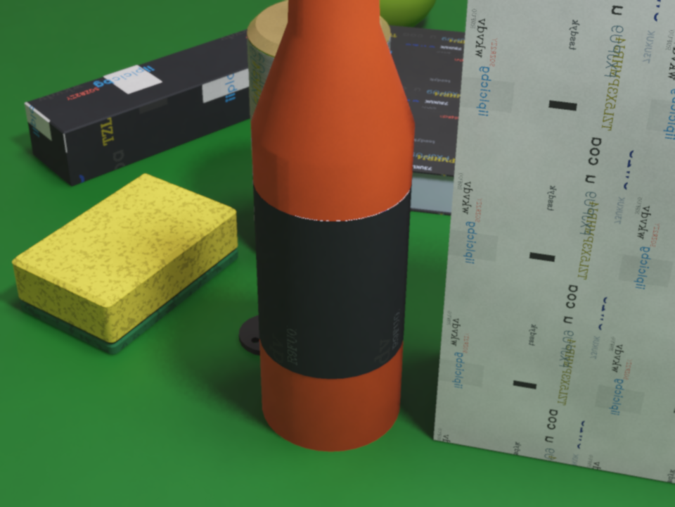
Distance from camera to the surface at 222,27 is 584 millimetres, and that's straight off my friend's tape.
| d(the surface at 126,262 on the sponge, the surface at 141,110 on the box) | 102 millimetres |
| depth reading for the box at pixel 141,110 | 467 millimetres |
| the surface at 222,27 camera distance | 584 millimetres |
